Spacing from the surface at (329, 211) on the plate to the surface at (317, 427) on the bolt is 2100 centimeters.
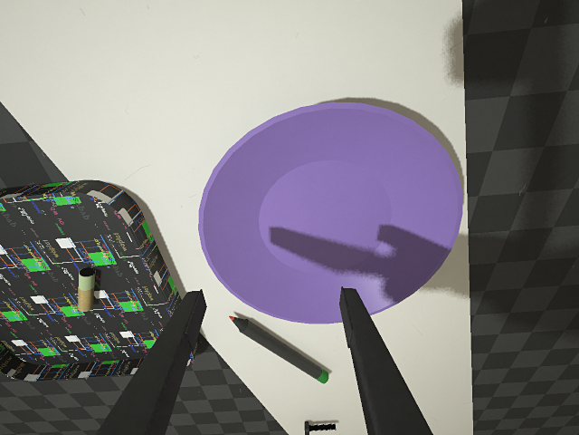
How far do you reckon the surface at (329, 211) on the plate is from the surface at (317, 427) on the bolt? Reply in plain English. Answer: I think there's been a mix-up: it looks like 33.1 centimeters, not 2100 centimeters.
